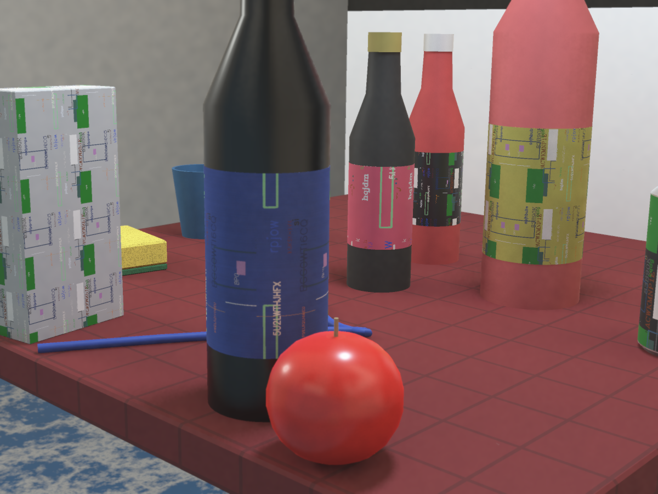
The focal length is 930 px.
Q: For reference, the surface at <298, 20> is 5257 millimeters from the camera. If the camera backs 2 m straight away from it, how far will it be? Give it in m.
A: 7.257 m
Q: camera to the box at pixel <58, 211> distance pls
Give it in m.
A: 0.821 m
